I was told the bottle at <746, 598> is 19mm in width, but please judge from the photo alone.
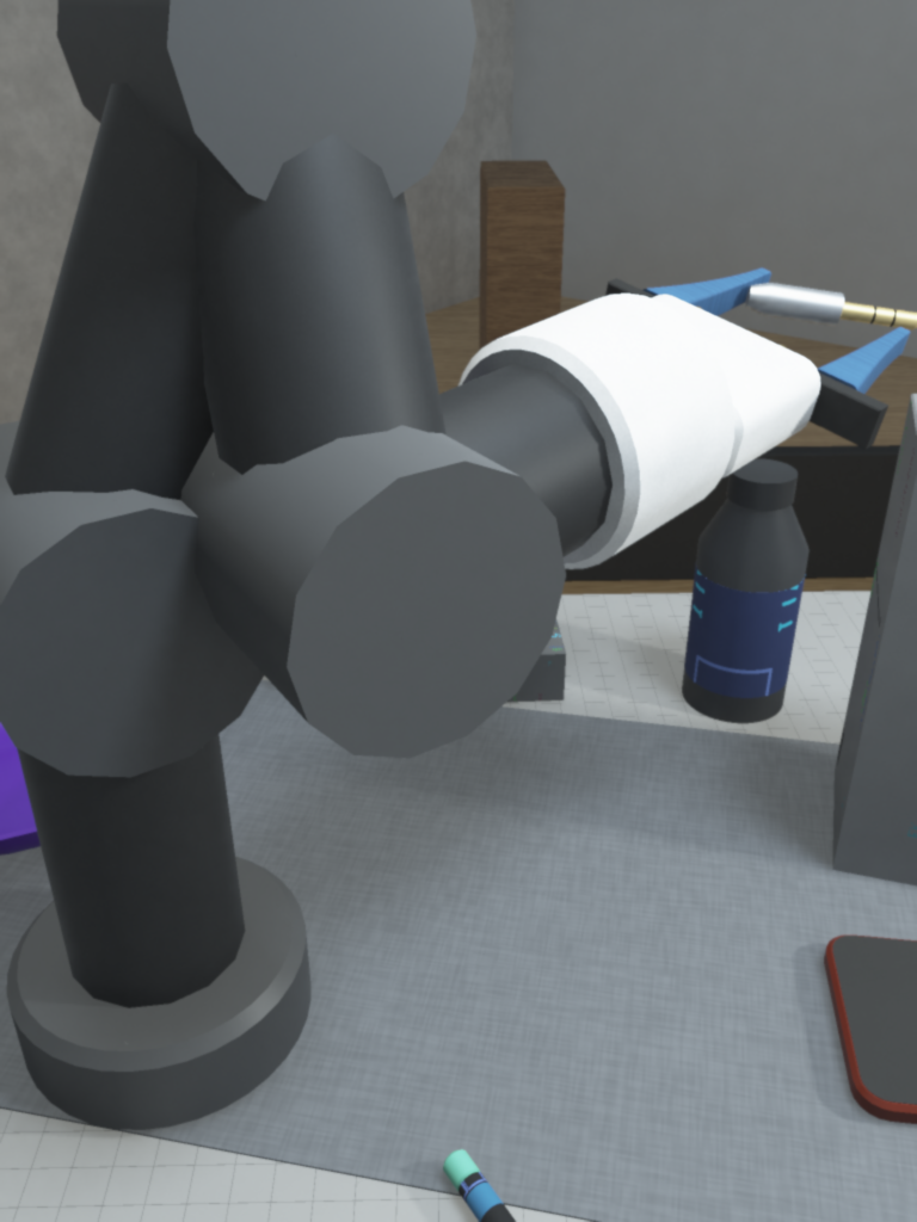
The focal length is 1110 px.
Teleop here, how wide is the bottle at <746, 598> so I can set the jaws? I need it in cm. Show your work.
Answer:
Depth ≈ 51.8 cm
Edges: (694, 582), (800, 599)
Span in pixels = √((800 − 694)² + (599 − 582)²) = 107 px
Physical span = depth × span in pixels / focal length = 51.8 × 107 / 1110 = 5.0 cm
